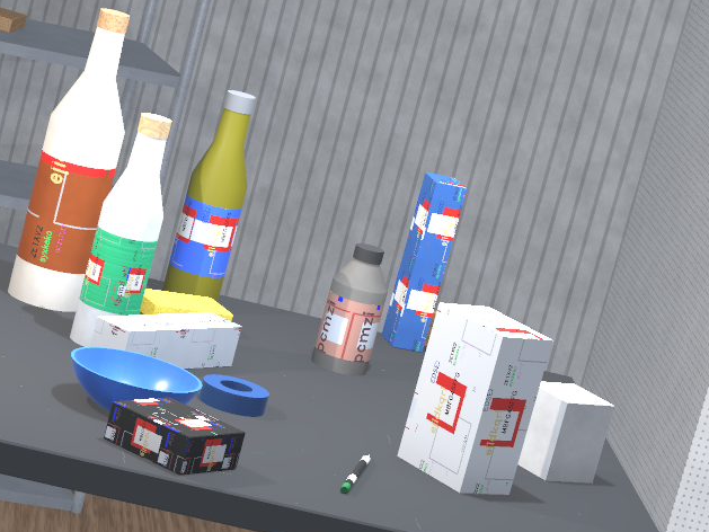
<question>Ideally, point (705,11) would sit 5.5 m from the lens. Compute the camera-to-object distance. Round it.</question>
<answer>Looks like 5.6 m.</answer>
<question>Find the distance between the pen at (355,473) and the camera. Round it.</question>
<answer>Roughly 3.1 m from the viewpoint.</answer>
